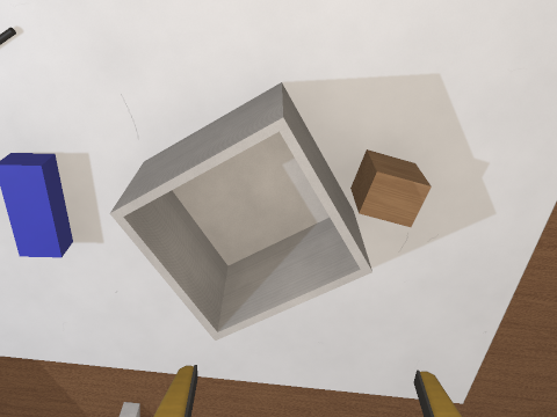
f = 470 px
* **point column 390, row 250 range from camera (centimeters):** 39.7
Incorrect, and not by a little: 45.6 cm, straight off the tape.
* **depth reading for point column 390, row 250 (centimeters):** 45.6
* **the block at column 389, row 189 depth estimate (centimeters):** 37.2
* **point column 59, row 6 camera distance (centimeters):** 35.2
